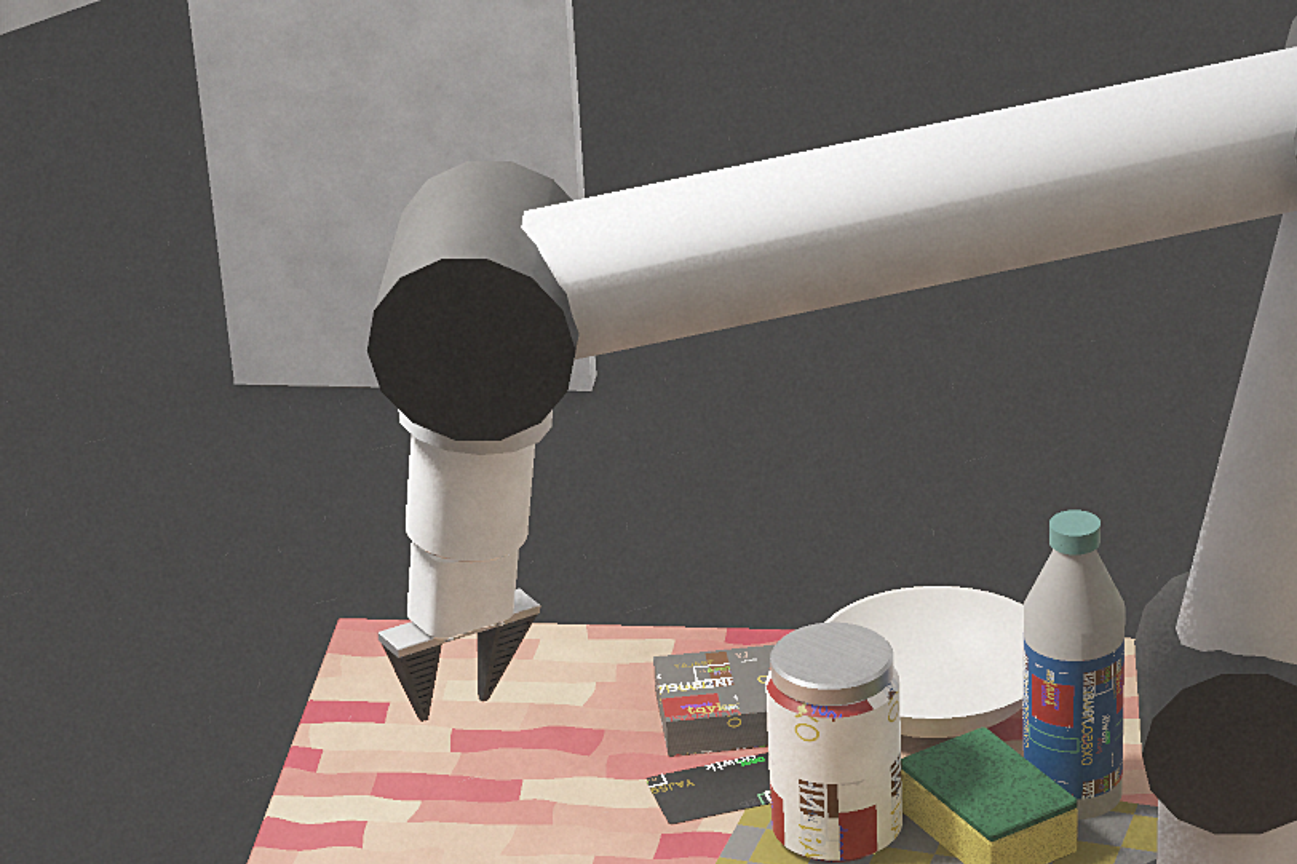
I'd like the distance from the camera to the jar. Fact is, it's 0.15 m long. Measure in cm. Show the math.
Physical size = 15.0 cm (as stated)
Opposite edges: (832, 623), (836, 861)
Size in pixels = √((836 - 832)² + (861 - 623)²) = 238 px
Focal length ≈ 3860 px
Distance from the camera = focal length · physical size / size in pixels = 3860 · 15.0 / 238 = 243.3 cm
